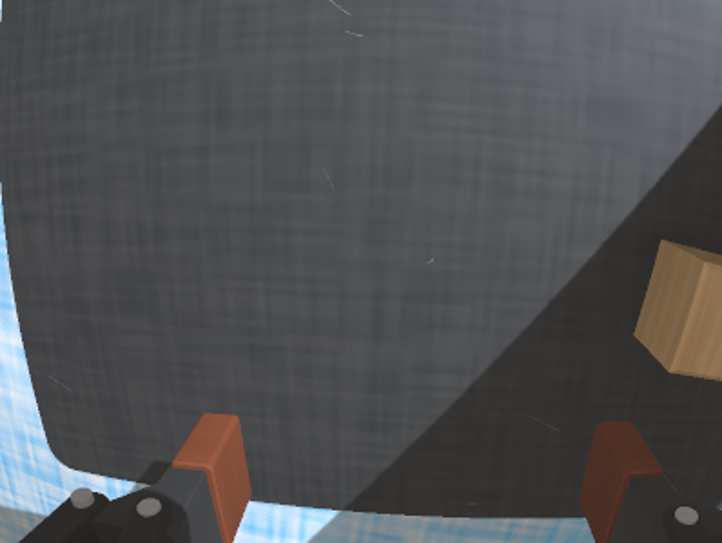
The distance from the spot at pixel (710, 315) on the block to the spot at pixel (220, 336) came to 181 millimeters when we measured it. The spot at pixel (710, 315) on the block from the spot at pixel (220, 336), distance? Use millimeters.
181
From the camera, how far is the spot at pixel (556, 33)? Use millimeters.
164
